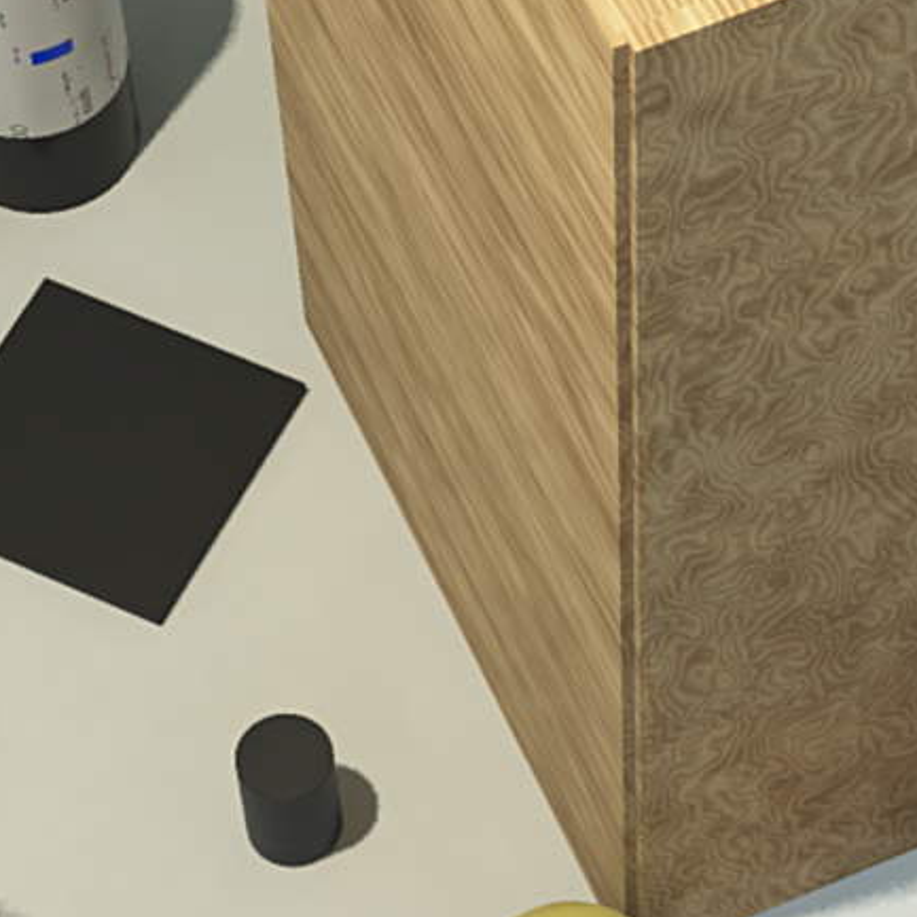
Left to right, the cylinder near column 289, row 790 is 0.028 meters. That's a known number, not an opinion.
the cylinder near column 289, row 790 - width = 0.028 meters.
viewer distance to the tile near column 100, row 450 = 1.33 meters.
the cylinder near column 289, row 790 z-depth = 1.22 meters.
